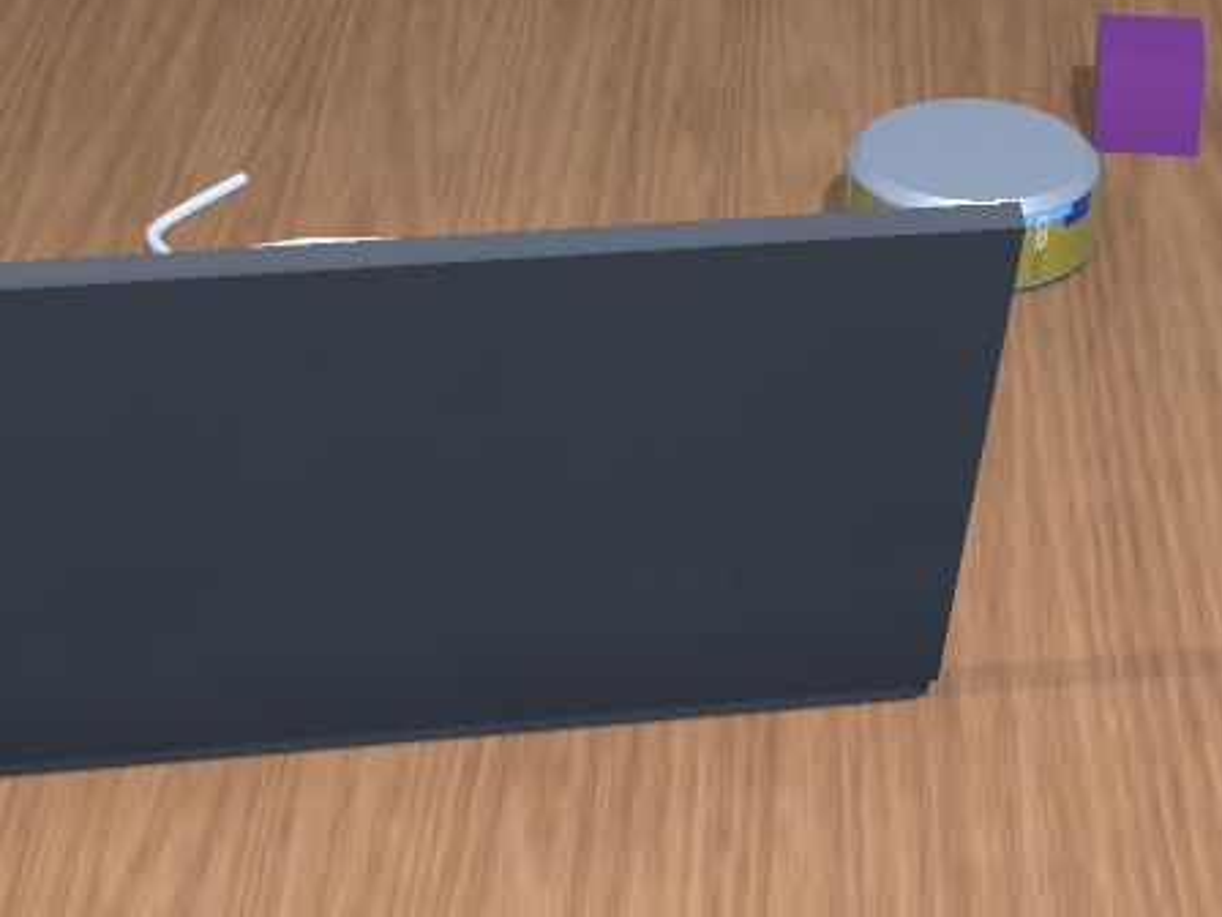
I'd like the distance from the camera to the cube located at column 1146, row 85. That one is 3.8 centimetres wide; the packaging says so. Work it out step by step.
True span ≈ 3.8 cm (your figure)
Edge pixels: (1096, 82), (1202, 87)
Apparent span = √((1202 − 1096)² + (87 − 82)²) = 106 px
Focal length ≈ 3420 px
Distance = focal length × true span / apparent span = 3420 × 3.8 / 106 = 122.6 cm
